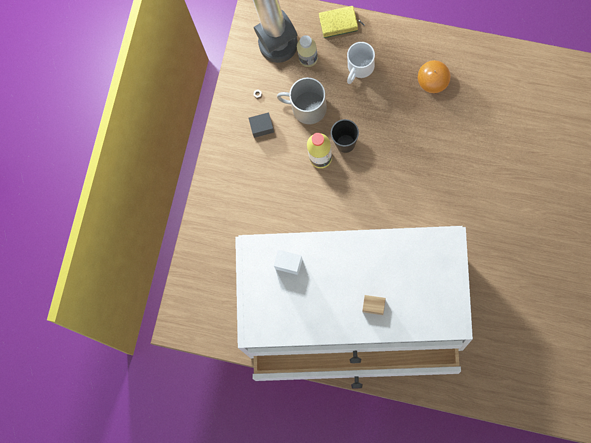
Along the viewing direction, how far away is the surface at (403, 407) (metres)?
Around 3.6 m.
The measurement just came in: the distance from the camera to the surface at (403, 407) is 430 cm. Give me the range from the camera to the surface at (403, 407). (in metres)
4.3 m.
